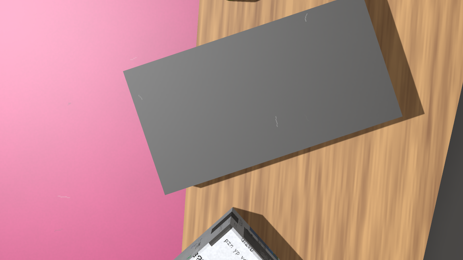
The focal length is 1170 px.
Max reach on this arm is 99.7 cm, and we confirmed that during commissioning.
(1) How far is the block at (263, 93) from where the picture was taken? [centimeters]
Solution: 37.4
